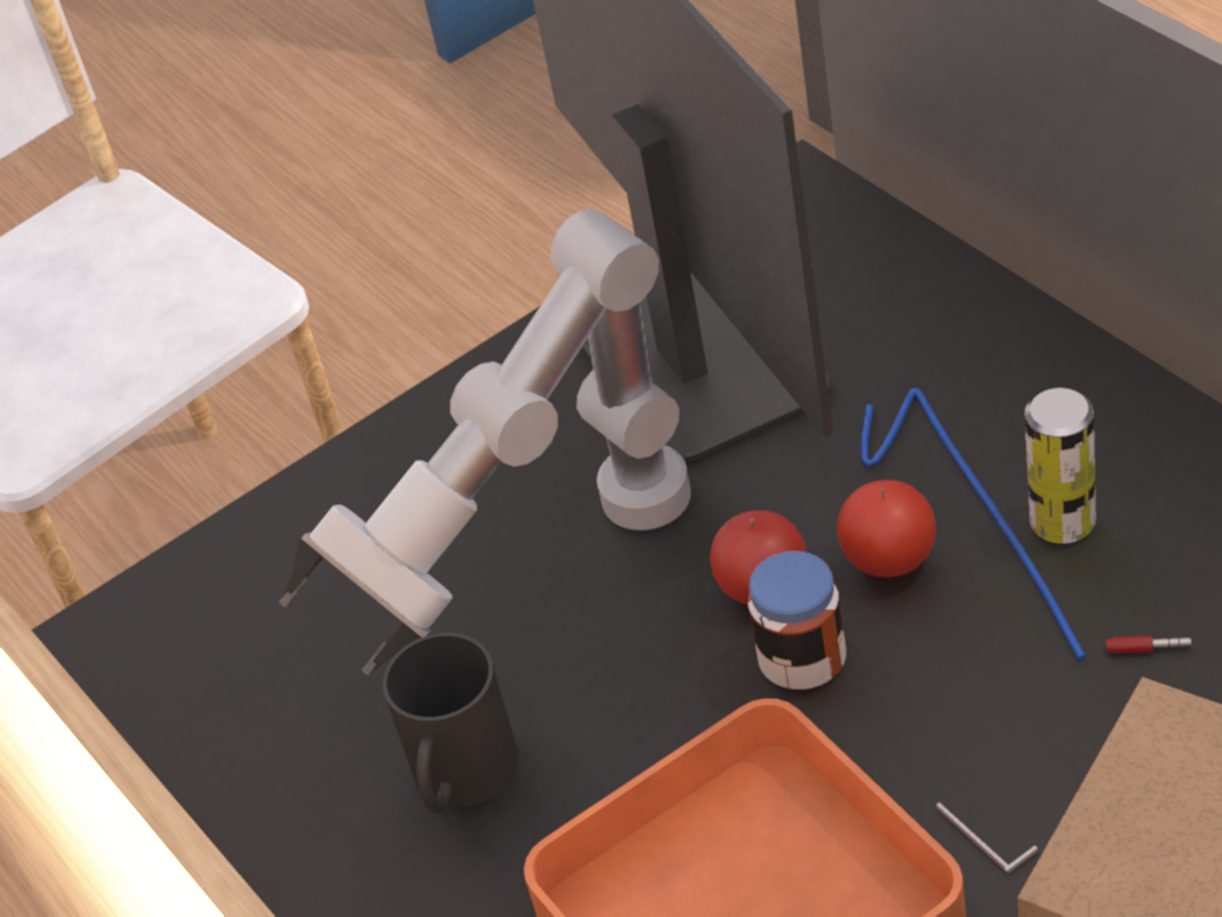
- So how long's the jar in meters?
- It measures roughly 0.11 metres.
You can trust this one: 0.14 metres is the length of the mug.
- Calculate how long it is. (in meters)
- Using the given value, 0.14 metres.
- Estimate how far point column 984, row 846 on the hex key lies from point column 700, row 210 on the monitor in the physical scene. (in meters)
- It comes to 0.58 metres.
